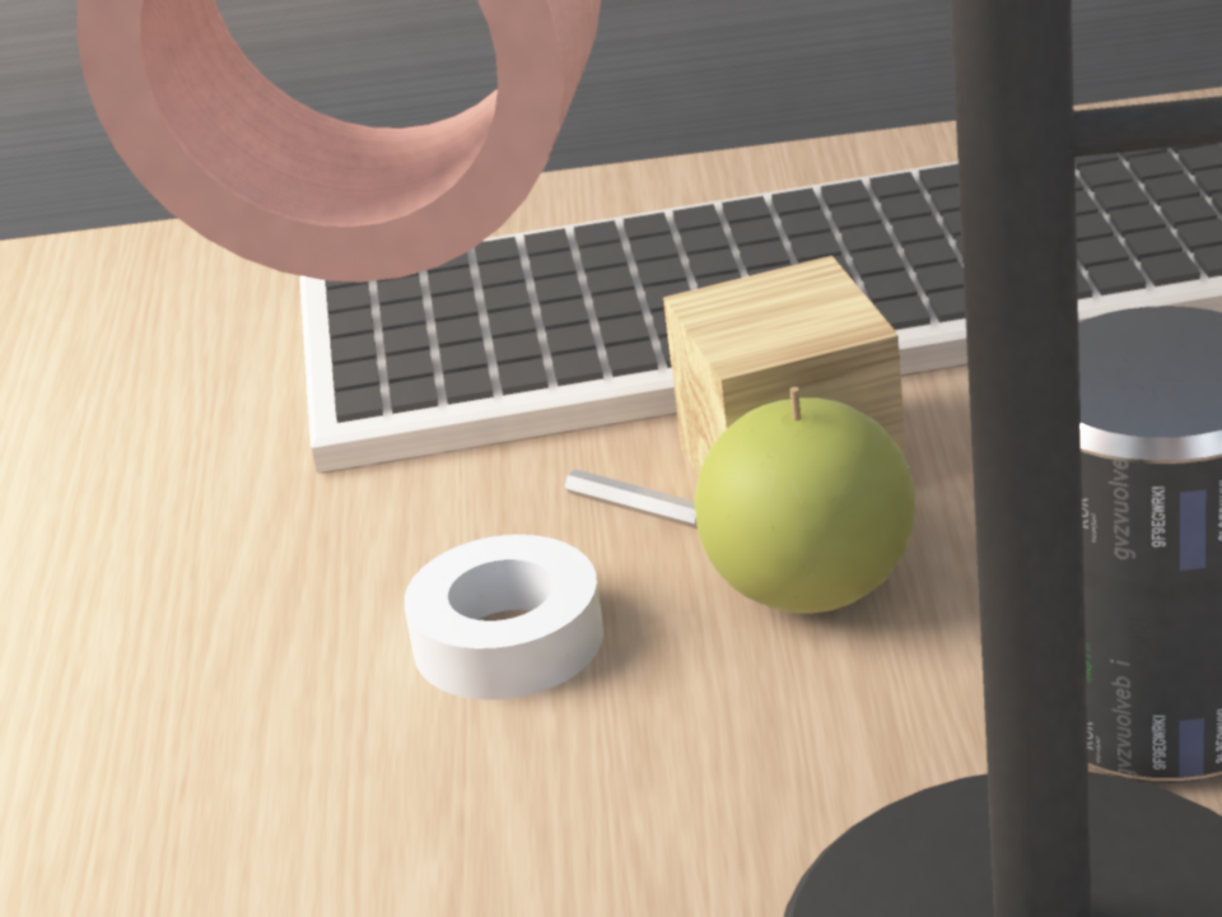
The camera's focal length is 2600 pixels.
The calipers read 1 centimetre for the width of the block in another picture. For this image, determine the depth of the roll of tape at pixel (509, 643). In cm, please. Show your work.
True size ≈ 5.6 cm
Endpoints: (410, 633), (598, 601)
Size in pixels = sqrt((598 - 410)^2 + (633 - 601)^2) = 191 px
Depth = focal length * true size / size in pixels = 2600 * 5.6 / 191 = 76.2 cm
